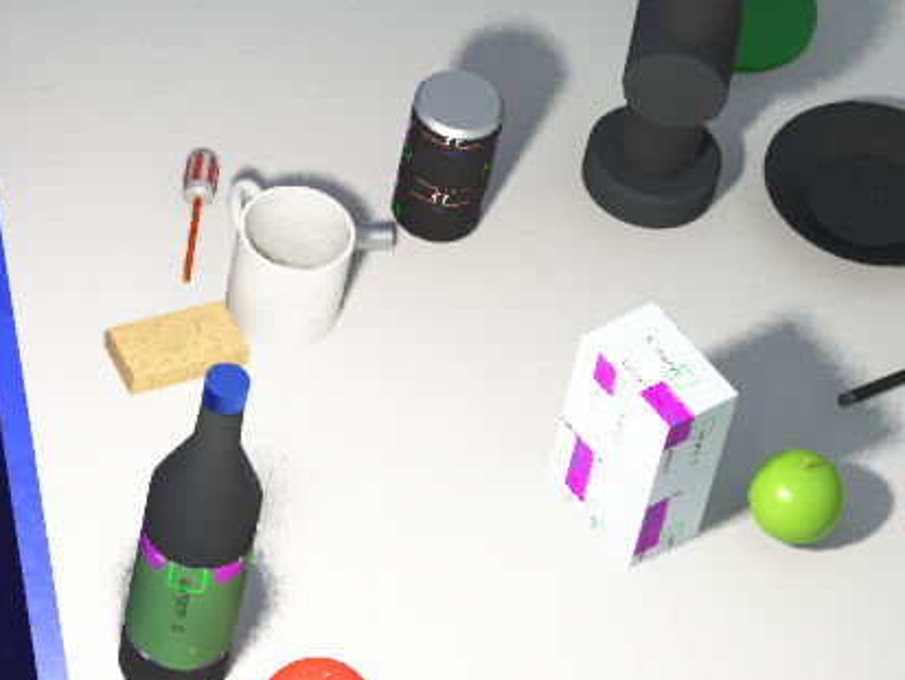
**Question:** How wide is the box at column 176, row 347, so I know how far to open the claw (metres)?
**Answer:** 0.05

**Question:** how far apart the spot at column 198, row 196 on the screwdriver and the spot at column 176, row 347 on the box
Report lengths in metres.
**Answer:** 0.15

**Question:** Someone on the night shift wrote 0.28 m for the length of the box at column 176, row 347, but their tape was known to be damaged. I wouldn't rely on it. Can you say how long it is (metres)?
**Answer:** 0.1

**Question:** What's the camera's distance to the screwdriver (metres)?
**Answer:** 4.51

